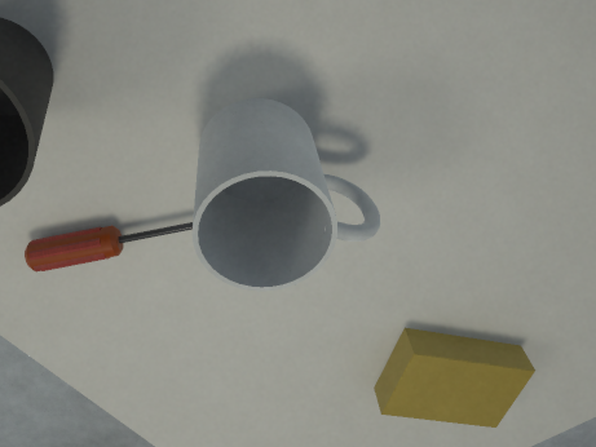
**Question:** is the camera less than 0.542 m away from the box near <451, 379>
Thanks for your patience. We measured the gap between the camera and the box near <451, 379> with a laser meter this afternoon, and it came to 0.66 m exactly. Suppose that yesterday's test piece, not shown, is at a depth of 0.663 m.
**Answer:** No.

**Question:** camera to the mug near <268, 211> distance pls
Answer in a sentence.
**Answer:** The mug near <268, 211> is at a depth of 0.532 m.

